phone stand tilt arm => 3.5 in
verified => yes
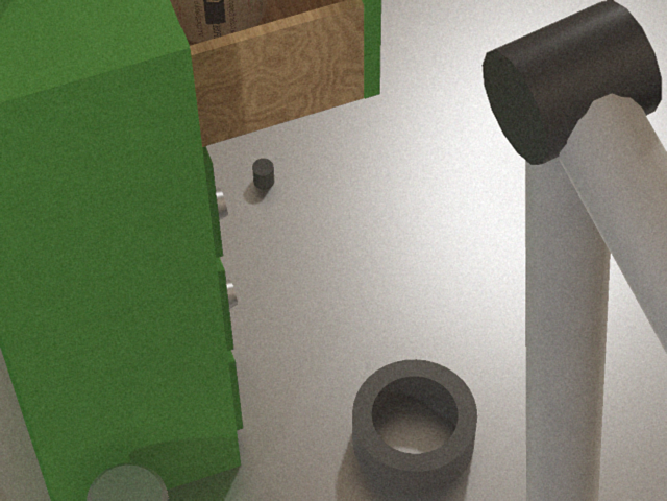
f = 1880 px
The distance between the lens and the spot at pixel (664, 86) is 74.6 in.
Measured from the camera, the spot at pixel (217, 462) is 65.1 in away.
